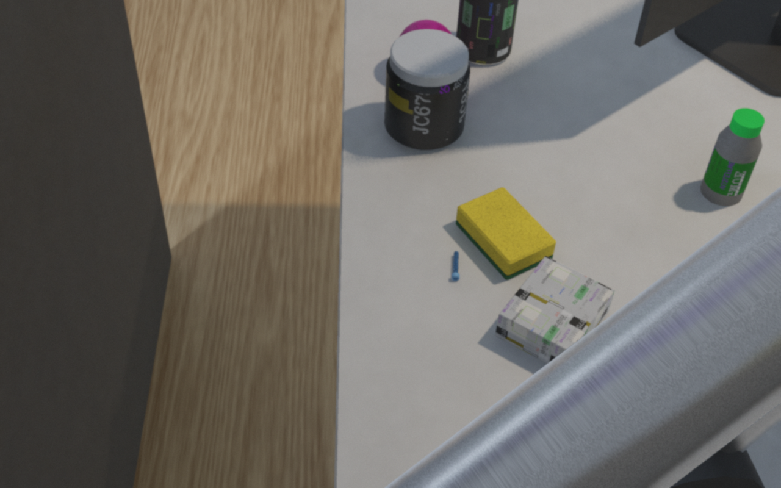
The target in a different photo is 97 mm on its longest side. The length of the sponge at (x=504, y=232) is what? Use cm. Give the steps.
Depth ≈ 99.9 cm
Edges: (475, 198), (536, 266)
Span in the image = √((536 − 475)² + (266 − 198)²) = 91 px
Focal length ≈ 1040 px
Actual span = depth × span in the image / focal length = 99.9 × 91 / 1040 = 8.7 cm
